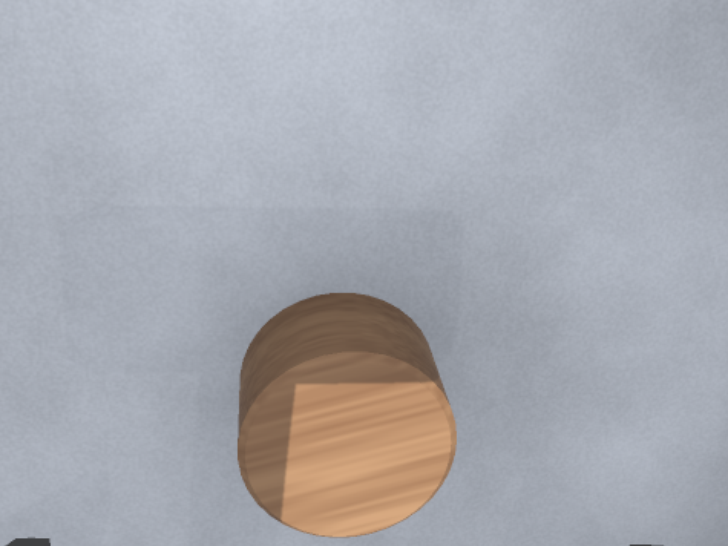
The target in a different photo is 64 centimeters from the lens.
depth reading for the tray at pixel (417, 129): 16.1 centimeters.
